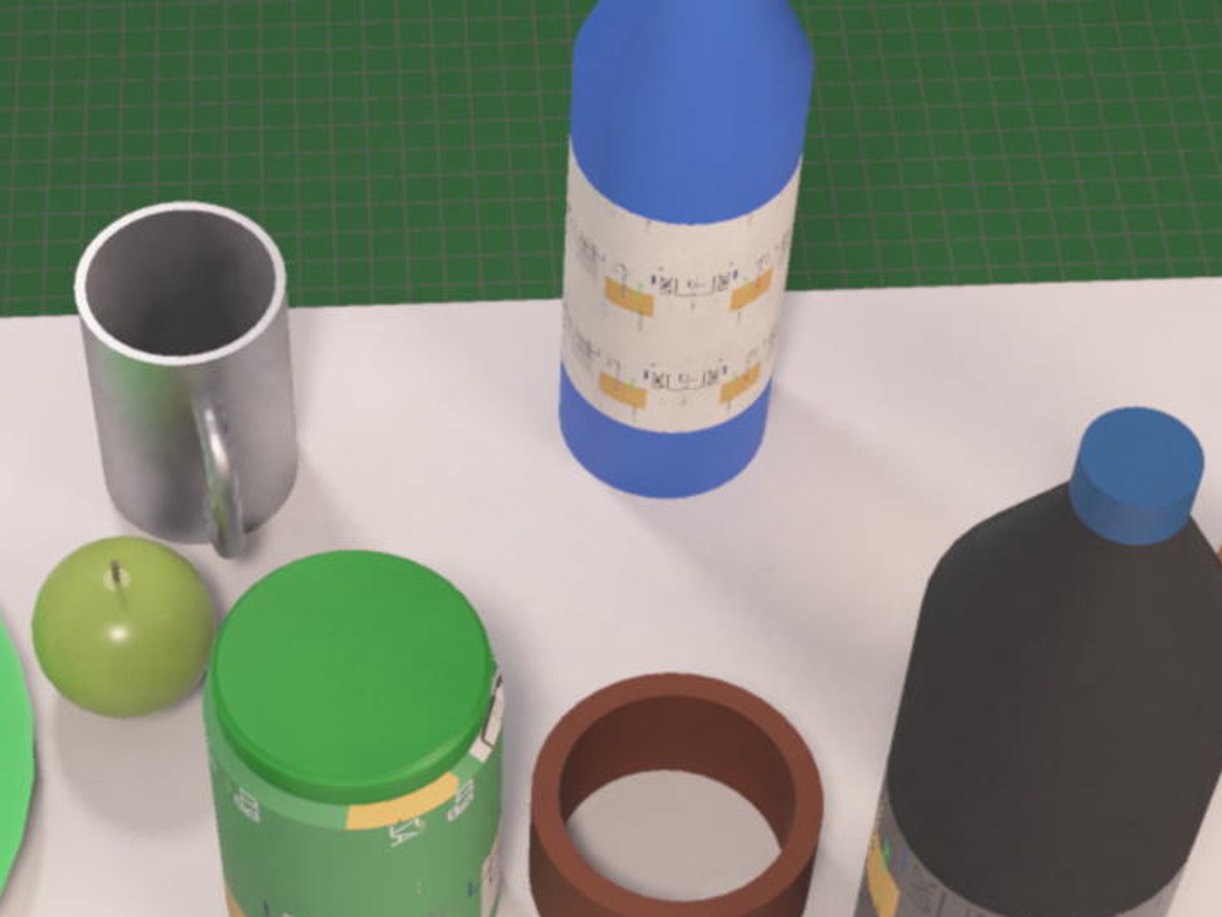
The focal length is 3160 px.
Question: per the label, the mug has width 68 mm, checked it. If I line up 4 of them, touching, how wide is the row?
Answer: 272 mm

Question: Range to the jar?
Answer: around 905 mm

